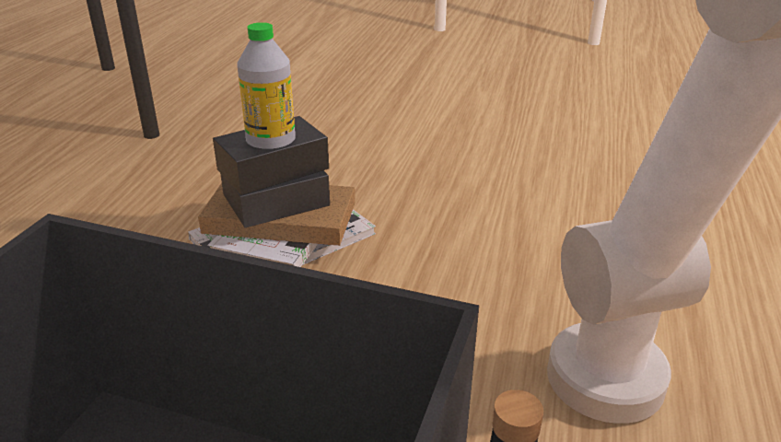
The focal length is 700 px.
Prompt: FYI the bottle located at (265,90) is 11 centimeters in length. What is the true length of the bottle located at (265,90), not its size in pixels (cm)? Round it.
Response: 11 centimeters

